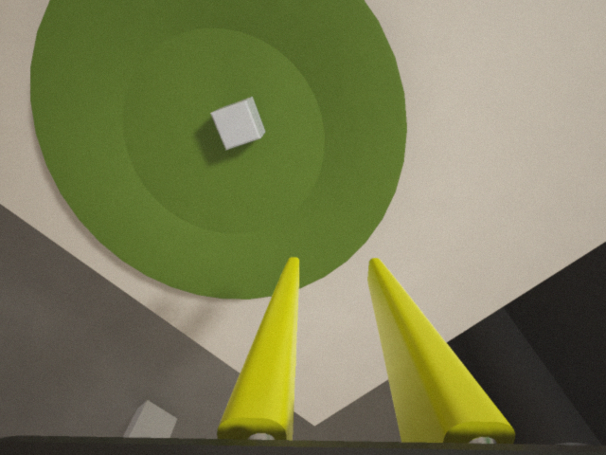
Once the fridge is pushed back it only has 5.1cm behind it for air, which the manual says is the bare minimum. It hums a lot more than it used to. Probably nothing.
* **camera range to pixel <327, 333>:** 30.3cm
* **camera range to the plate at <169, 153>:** 23.9cm
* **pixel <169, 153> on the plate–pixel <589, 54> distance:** 25.7cm
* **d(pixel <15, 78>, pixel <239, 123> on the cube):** 14.9cm
